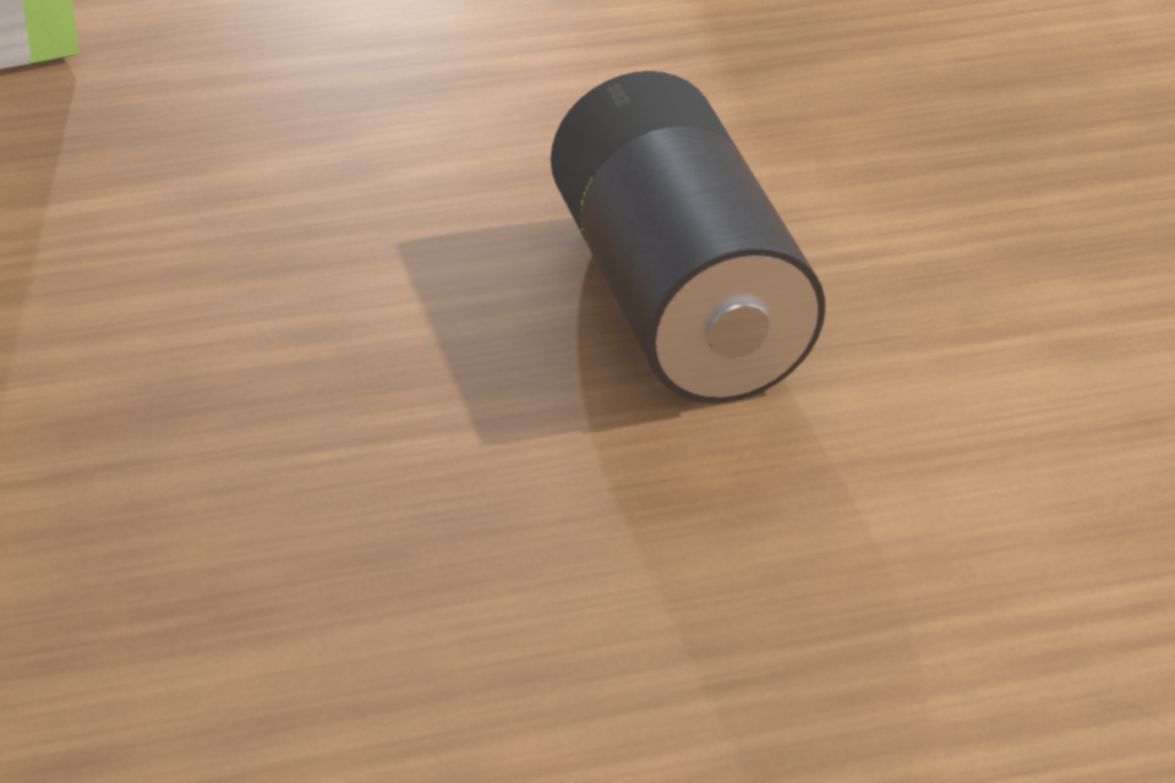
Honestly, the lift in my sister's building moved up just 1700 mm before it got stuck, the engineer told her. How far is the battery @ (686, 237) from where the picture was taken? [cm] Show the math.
Real size: about 3.2 cm
Edges: (607, 282), (761, 190)
Apparent size = sqrt((761 - 607)^2 + (282 - 190)^2) = 179 px
Focal length: about 2930 px
Depth = focal length * real size / apparent size = 2930 * 3.2 / 179 = 52.4 cm
